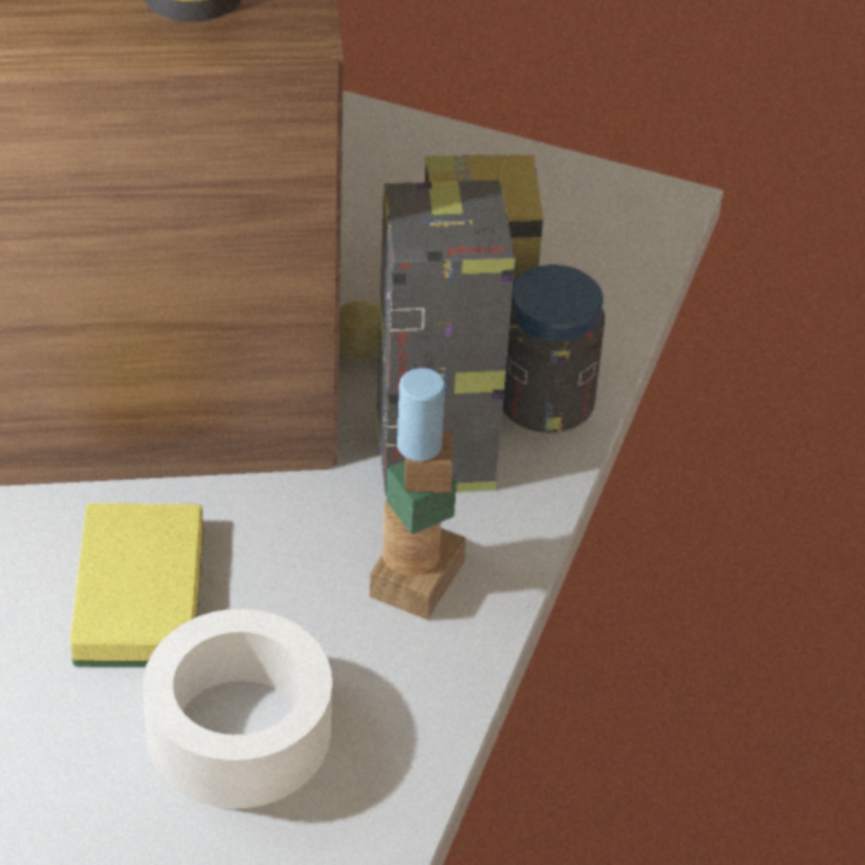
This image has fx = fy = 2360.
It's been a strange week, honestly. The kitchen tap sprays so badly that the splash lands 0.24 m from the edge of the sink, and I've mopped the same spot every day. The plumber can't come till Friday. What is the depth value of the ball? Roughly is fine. Measured from the camera, the ball is 1.6 m away.
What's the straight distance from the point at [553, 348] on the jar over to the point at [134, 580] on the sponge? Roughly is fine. The 3D distance between the point at [553, 348] on the jar and the point at [134, 580] on the sponge comes to 0.3 m.
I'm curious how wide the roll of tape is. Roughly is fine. For the roll of tape, the width is 0.1 m.
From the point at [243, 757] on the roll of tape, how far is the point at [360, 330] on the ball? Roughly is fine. A straight line from the point at [243, 757] on the roll of tape to the point at [360, 330] on the ball would be 0.4 m long.
